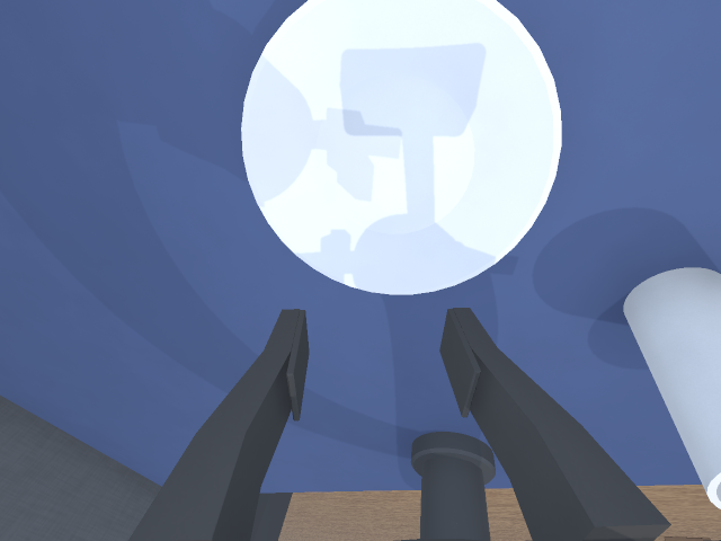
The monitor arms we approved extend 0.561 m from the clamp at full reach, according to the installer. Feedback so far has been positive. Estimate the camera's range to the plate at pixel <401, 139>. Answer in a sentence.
The camera is 0.17 m from the plate at pixel <401, 139>.
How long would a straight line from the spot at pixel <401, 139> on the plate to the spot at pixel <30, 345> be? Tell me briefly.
About 0.524 m.
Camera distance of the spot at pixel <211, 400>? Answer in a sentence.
It's about 0.401 m away.
